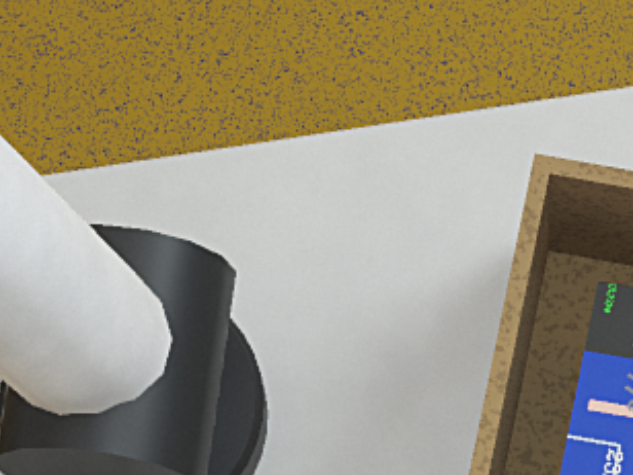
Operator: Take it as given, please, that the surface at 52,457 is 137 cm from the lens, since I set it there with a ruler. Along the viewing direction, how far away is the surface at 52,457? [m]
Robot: 1.37 m.
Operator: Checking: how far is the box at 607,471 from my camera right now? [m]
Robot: 1.38 m.
